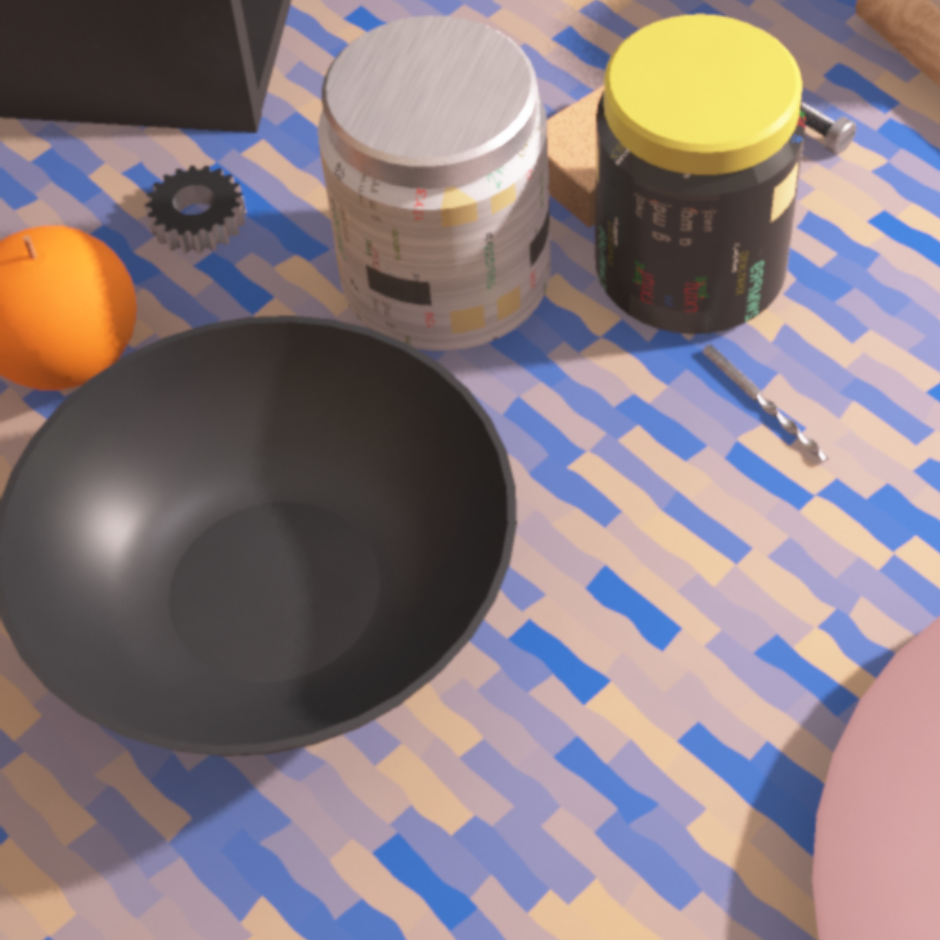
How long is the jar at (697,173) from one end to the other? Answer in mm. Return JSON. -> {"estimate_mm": 118}
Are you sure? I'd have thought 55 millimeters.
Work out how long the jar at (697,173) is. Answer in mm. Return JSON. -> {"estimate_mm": 118}
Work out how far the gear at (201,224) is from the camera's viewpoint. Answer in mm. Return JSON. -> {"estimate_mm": 742}
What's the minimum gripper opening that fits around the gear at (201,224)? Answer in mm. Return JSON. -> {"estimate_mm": 38}
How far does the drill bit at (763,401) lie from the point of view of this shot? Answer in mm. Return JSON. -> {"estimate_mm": 698}
